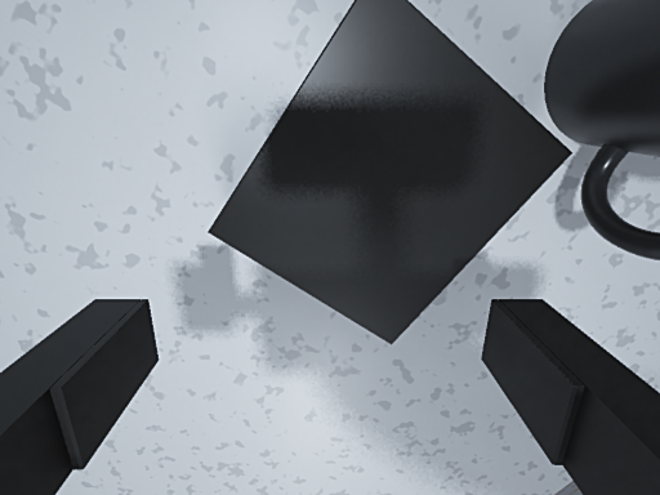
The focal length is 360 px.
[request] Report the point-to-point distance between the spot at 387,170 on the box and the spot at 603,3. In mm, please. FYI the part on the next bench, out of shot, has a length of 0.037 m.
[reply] 111 mm.
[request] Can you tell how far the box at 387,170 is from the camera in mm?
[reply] 151 mm.
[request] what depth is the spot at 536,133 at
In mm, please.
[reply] 147 mm.
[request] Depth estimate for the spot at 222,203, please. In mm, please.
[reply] 191 mm.
